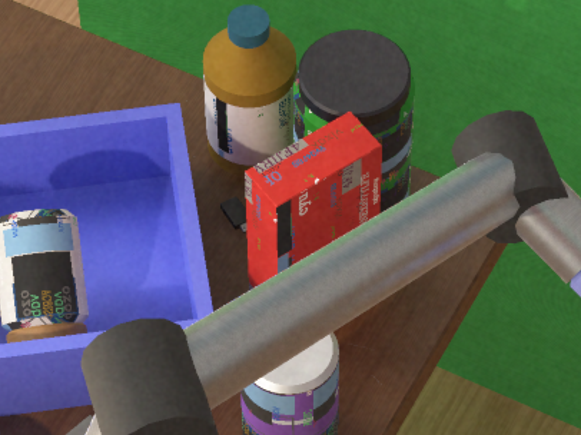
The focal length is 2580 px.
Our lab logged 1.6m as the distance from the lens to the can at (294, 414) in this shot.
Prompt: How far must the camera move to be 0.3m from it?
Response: 1.3m.

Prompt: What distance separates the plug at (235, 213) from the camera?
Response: 1.79m.

